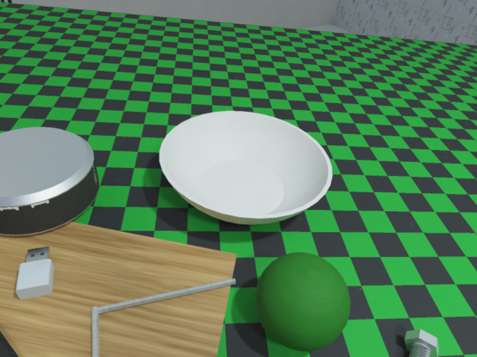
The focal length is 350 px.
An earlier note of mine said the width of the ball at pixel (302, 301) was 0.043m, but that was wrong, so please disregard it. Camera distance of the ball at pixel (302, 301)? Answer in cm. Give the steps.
True size ~ 4.8 cm
Endpoints: (255, 301), (349, 301)
Apparent size = 349 - 255 = 94 px
Depth = focal length * true size / apparent size = 350 * 4.8 / 94 = 17.9 cm
